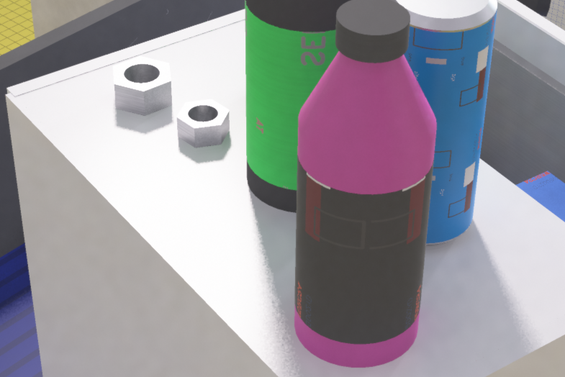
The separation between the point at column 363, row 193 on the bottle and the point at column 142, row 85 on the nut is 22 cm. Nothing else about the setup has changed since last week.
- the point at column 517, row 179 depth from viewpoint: 87 cm
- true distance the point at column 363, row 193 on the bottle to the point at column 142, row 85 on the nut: 22 cm
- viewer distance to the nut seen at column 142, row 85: 71 cm
